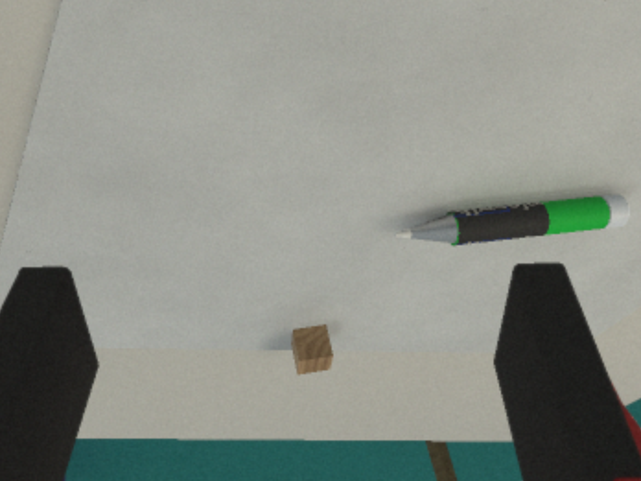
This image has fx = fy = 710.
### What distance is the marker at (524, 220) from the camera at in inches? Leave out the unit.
12.9

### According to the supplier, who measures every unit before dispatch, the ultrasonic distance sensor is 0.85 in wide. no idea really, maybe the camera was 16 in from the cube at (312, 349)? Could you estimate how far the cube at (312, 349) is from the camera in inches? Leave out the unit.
15.6

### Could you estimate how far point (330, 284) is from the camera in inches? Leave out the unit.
14.4

